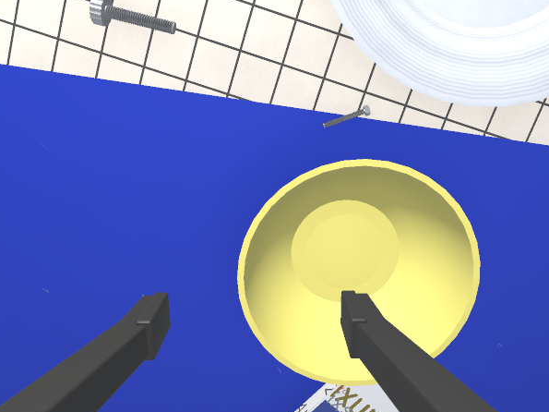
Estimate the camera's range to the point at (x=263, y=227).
20.4 centimetres.

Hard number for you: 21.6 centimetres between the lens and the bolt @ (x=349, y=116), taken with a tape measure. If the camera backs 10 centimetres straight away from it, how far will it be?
31.6 centimetres.

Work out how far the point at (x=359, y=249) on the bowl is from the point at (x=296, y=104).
8.6 centimetres.

